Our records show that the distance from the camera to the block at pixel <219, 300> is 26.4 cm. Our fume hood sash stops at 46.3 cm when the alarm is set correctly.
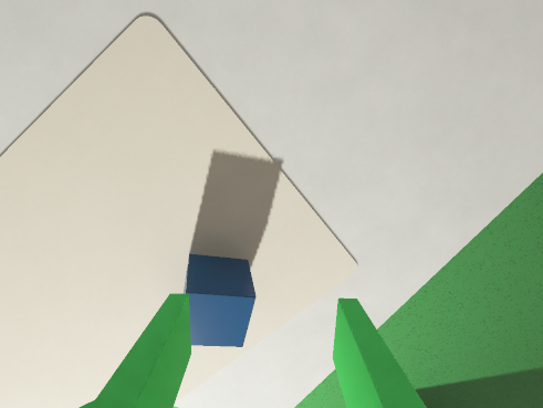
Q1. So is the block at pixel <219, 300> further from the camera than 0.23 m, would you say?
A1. yes

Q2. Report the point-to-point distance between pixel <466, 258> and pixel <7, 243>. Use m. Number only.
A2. 1.666

